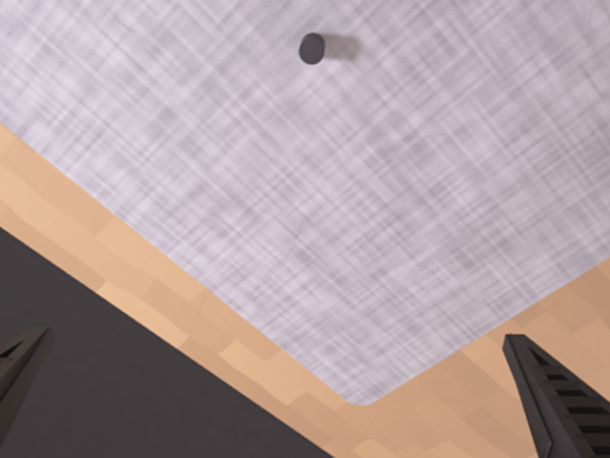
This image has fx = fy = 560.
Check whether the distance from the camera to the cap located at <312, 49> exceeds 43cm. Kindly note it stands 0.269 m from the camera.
No.
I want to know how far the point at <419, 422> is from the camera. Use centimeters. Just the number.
41.4
